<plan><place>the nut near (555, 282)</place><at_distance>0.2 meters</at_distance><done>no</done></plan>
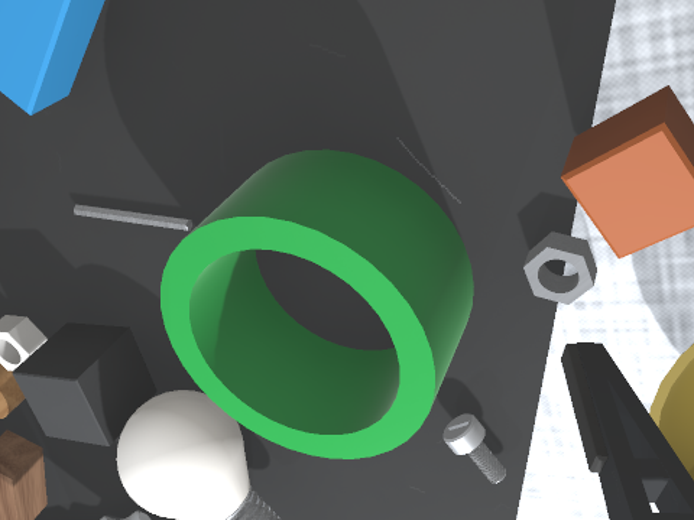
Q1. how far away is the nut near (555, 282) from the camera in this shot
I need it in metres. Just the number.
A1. 0.24

